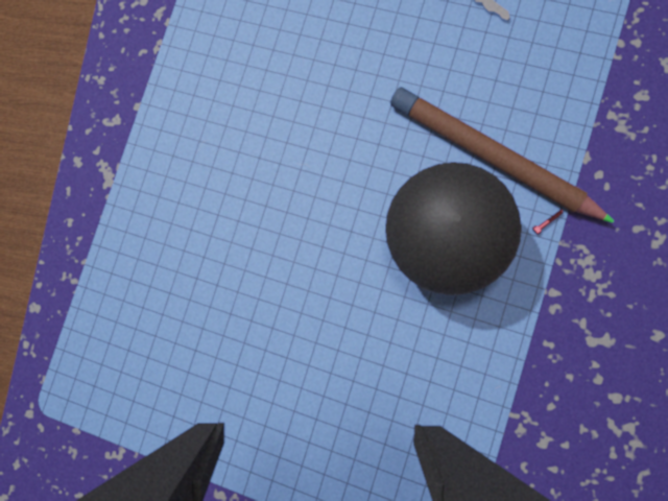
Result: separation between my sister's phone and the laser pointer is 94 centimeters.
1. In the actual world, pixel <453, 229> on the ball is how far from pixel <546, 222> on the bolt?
8.4 centimeters
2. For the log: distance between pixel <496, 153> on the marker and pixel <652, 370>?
14 centimeters
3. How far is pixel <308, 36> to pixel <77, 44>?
94 centimeters
